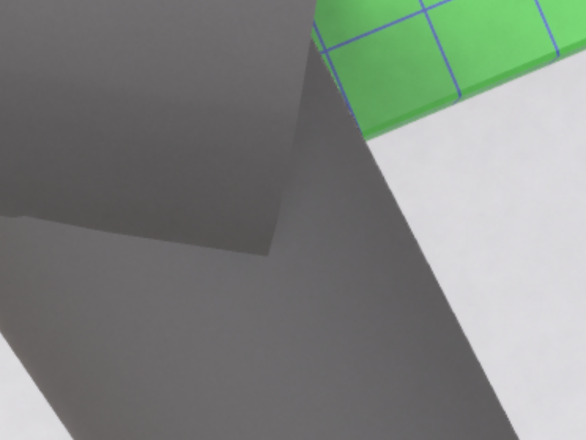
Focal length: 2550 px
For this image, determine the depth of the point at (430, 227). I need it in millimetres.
It's about 1771 mm away.
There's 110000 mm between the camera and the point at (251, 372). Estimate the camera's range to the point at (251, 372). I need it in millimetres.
About 465 mm, going by the photo. Is 110000 mm a typo?
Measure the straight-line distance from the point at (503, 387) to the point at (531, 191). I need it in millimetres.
137 mm
